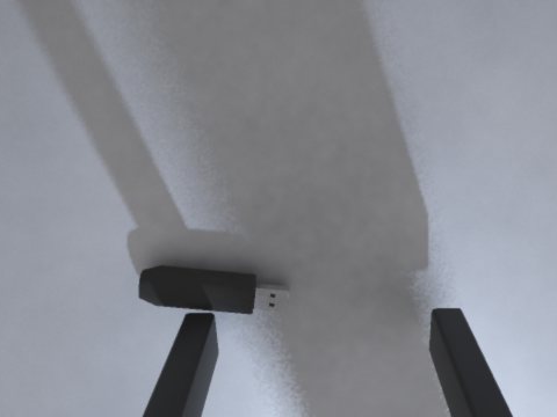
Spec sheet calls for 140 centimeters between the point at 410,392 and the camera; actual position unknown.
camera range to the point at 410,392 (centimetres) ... 20.1
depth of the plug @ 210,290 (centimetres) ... 17.9
